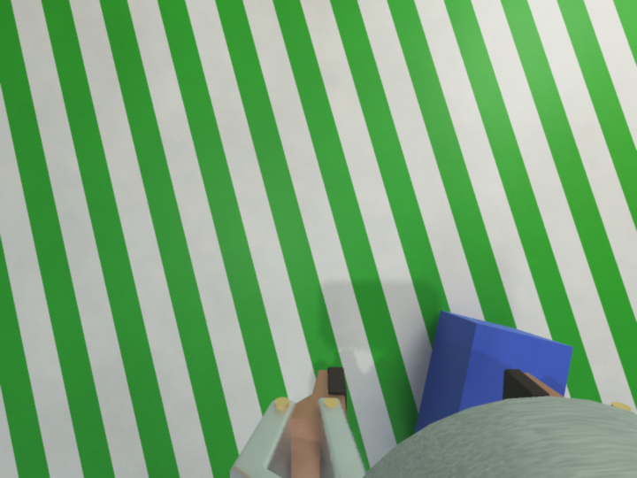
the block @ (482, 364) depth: 15.1cm.
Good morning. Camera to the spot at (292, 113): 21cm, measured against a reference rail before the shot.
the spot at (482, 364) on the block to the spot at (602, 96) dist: 19cm.
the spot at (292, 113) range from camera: 21cm.
